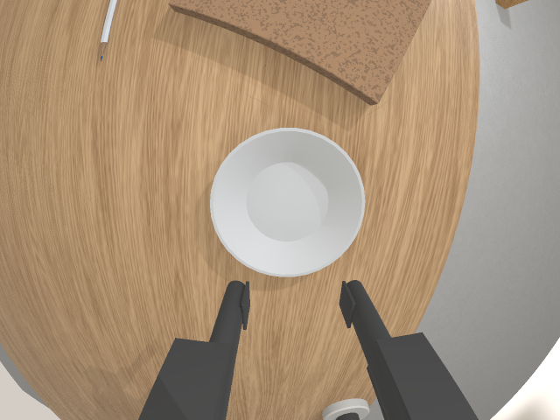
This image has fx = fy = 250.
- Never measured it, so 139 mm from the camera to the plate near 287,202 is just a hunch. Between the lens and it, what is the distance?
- ~237 mm
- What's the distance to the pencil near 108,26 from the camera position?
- ~172 mm
